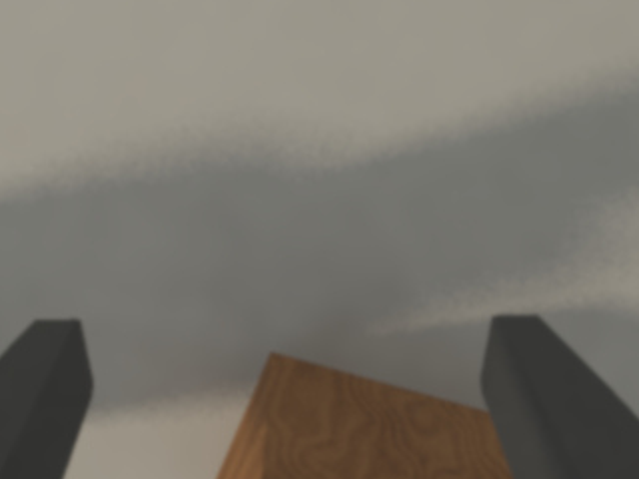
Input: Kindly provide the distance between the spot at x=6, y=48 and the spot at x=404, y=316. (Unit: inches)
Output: approximately 3.7in
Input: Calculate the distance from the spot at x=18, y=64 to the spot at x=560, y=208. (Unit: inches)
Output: approximately 4.1in
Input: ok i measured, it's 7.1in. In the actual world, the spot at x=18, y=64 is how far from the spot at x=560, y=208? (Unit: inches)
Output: 7.1in
